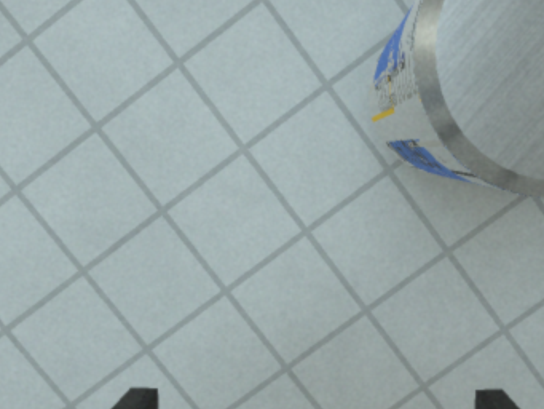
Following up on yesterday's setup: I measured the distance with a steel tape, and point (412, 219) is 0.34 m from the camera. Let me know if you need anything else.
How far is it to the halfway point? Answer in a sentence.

It works out to 0.17 m.

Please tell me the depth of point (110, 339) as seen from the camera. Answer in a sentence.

That's 0.363 m.

